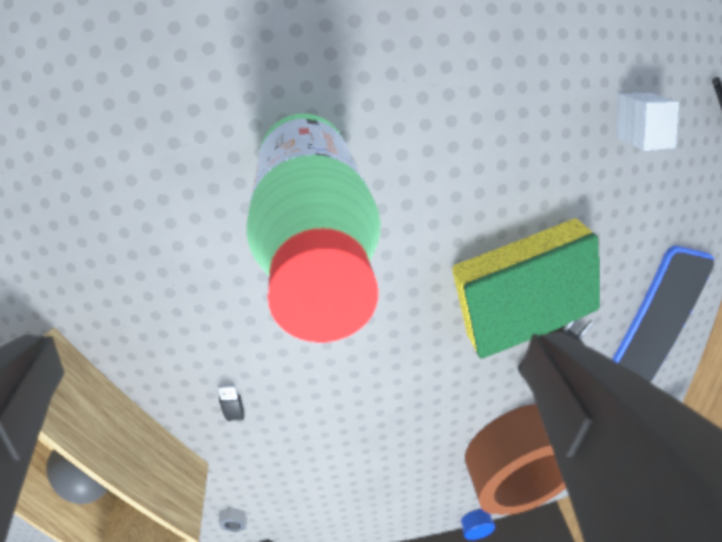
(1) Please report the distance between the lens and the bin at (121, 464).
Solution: 10.6 inches
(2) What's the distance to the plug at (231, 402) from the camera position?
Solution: 12.5 inches
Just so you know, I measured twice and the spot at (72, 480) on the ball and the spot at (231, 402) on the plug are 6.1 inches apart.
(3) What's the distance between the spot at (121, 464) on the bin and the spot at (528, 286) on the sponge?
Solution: 12.2 inches
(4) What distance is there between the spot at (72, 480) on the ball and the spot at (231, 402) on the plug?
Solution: 6.1 inches
